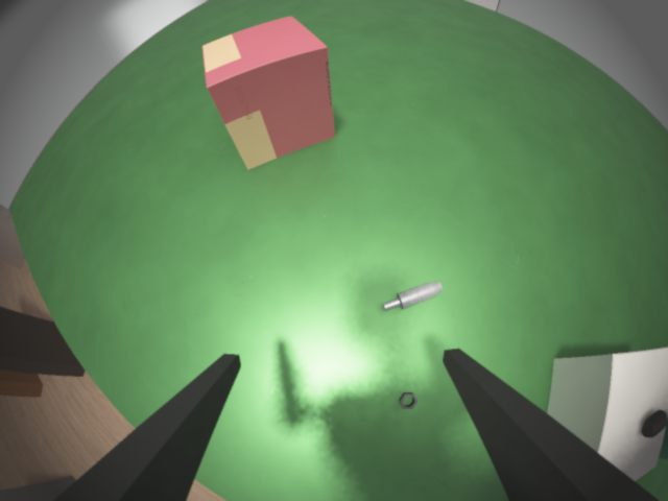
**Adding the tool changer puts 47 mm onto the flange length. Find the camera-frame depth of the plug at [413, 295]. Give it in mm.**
153

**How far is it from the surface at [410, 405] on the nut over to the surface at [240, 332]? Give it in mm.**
116

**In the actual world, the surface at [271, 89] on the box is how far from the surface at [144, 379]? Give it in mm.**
225

